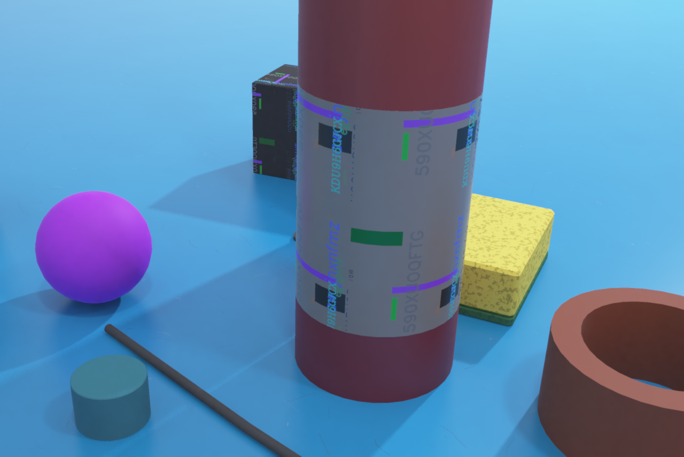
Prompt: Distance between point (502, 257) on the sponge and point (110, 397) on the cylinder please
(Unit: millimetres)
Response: 238

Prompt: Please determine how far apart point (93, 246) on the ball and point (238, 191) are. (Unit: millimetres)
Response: 207

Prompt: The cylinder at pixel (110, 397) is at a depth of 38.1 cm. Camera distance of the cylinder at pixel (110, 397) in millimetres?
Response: 381

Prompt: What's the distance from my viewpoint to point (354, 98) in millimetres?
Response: 356

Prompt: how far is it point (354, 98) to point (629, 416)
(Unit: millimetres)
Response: 182

